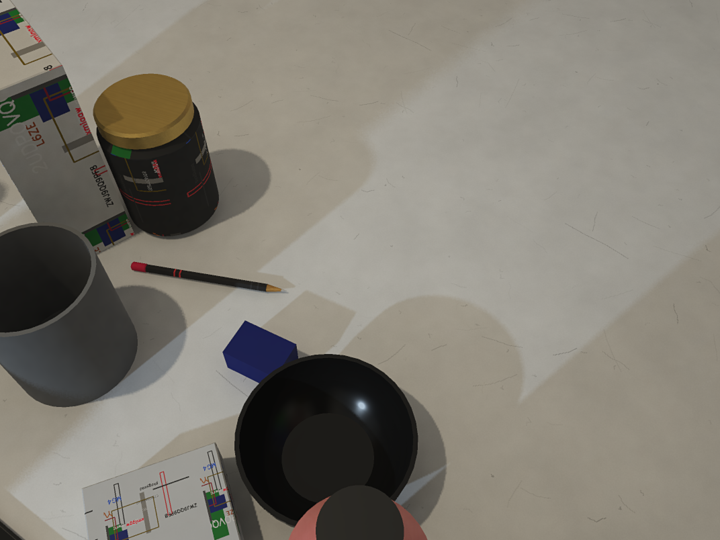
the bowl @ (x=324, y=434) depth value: 44.1 cm
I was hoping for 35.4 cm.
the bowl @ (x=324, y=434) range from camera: 44.1 cm
